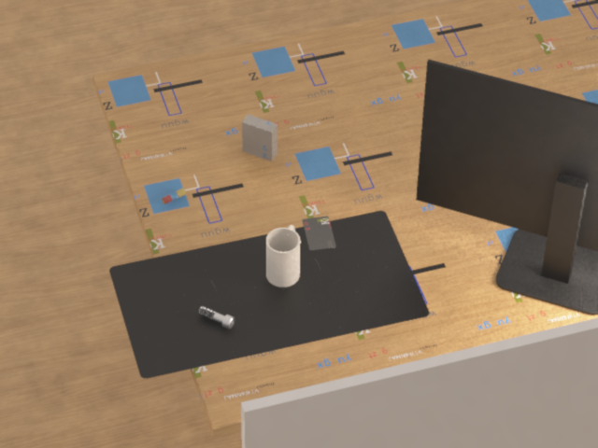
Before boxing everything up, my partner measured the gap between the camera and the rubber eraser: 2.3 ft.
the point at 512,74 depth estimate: 13.6 ft.
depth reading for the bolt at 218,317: 12 ft.
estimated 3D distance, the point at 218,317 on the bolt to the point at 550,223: 2.2 ft.
